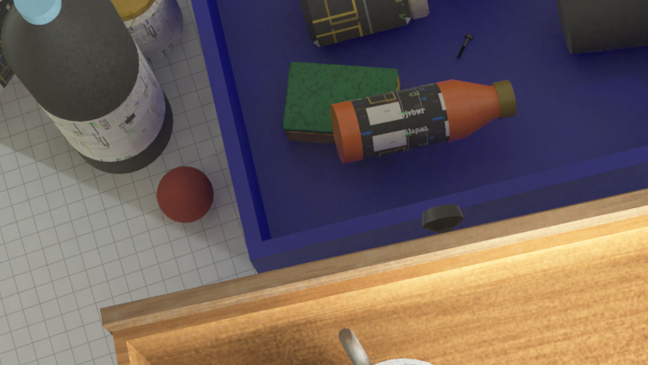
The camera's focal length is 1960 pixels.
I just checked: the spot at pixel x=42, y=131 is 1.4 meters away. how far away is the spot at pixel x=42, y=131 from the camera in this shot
1.4 meters

